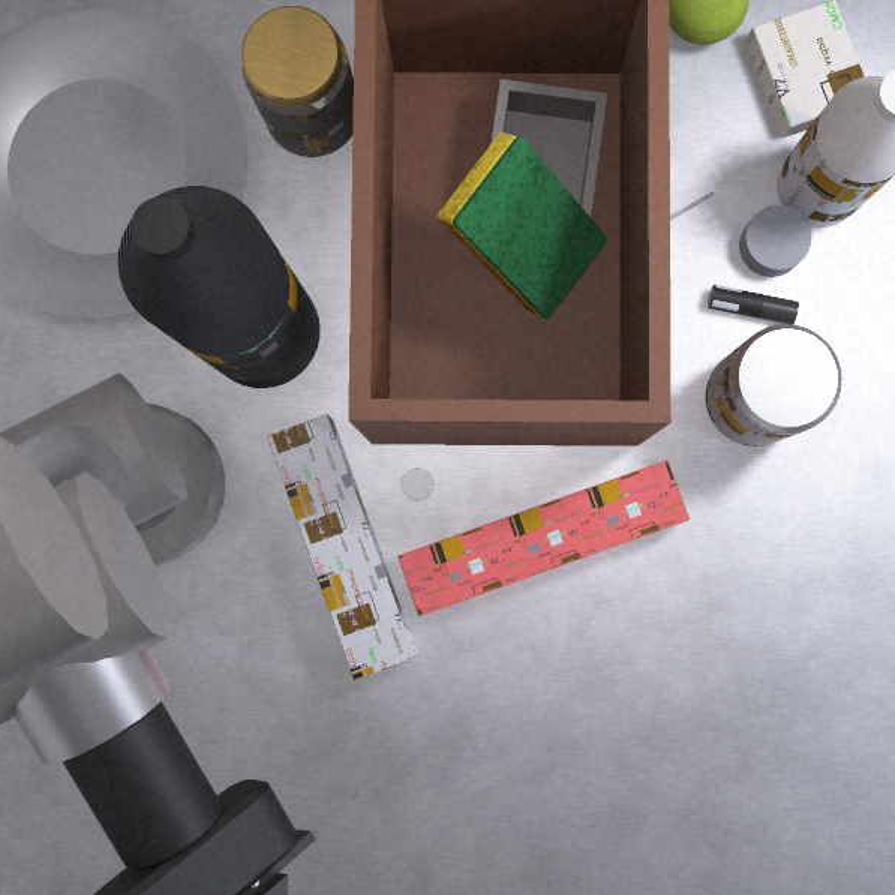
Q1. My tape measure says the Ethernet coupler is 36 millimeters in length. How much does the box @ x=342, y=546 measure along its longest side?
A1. roughly 186 millimeters

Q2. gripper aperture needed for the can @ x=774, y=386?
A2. roughly 71 millimeters

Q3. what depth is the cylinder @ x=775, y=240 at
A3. roughly 950 millimeters

